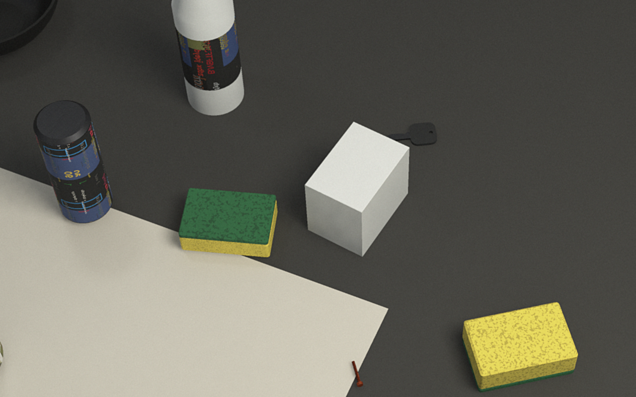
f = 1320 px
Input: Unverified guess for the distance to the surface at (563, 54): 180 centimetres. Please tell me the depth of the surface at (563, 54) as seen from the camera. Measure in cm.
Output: 142 centimetres
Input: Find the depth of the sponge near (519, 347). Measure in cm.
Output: 117.6 centimetres
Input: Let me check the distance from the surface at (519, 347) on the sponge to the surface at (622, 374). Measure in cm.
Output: 10.1 centimetres
